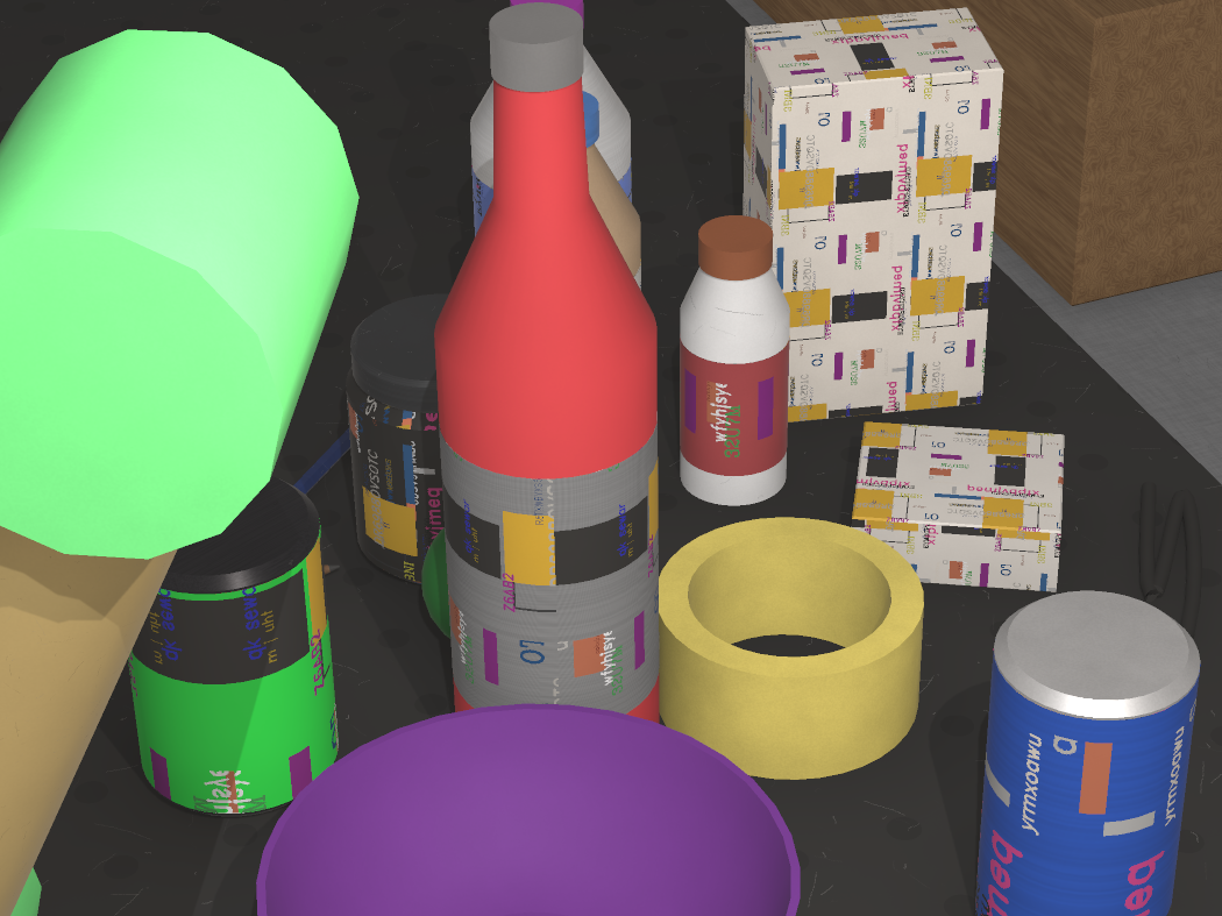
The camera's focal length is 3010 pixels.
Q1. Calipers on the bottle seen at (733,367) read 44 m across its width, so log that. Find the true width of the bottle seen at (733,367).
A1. It looks closer to 44 mm, so I'd double-check that 44 m.

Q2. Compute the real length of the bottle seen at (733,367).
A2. approximately 124 mm

